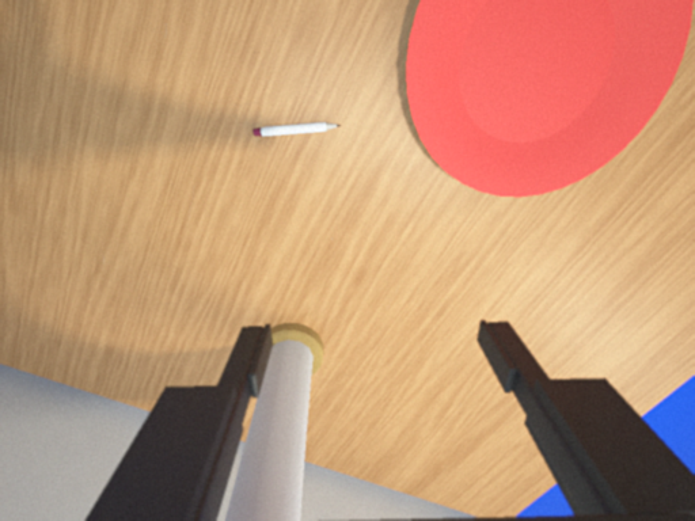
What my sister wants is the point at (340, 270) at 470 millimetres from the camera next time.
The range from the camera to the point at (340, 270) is 451 millimetres.
